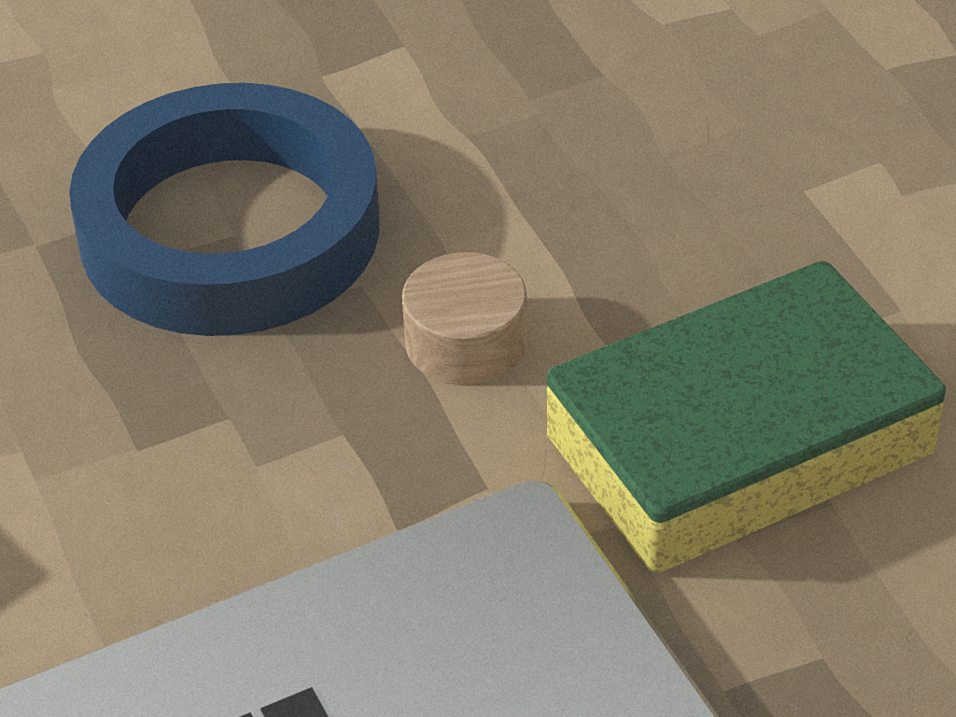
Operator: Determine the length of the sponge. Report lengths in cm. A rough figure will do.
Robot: 11 cm
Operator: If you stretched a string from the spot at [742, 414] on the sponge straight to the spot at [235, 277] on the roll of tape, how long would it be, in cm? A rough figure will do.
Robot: 18 cm
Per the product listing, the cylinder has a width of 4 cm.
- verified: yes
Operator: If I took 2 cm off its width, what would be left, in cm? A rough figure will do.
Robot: 2 cm
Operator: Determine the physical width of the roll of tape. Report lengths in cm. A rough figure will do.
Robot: 10 cm
